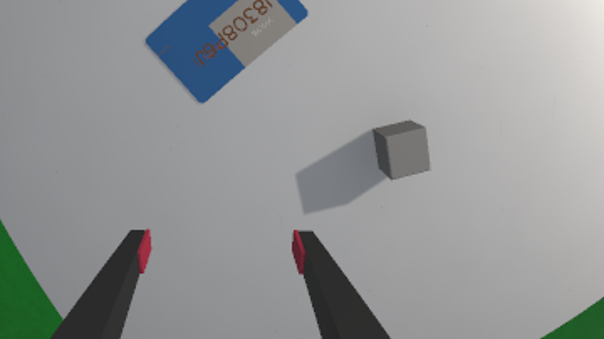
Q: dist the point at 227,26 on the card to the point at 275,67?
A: It comes to 38 millimeters.
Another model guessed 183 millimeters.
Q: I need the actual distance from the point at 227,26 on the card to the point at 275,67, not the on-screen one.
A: It comes to 38 millimeters.
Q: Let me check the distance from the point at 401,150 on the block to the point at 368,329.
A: They're about 149 millimeters apart.
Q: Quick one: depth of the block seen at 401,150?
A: Estimated at 225 millimeters.
